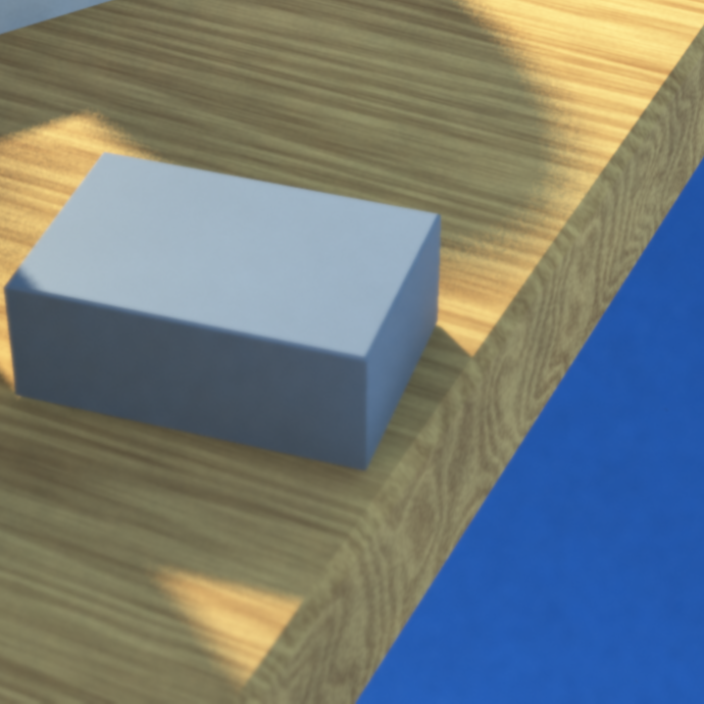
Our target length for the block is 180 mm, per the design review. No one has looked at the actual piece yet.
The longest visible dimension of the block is 55 mm.
